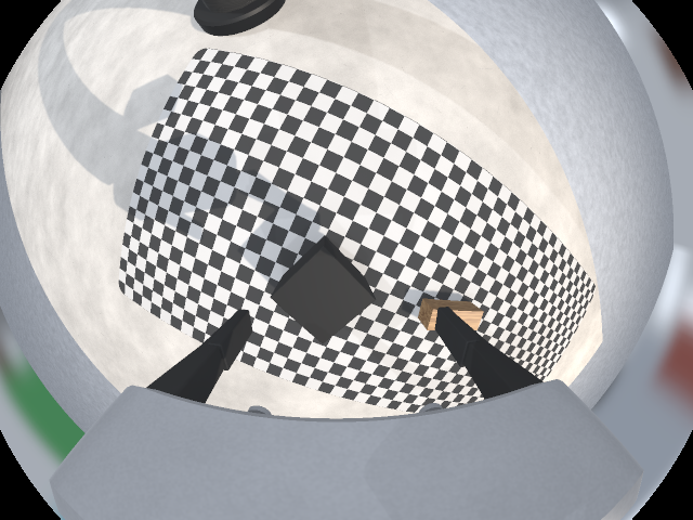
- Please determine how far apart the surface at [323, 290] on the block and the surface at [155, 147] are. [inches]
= 7.8
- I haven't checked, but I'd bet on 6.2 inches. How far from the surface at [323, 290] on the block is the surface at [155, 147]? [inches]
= 7.8
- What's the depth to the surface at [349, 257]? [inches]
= 7.4
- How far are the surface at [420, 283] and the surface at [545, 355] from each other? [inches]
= 10.2
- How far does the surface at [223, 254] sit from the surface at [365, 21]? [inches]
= 9.6
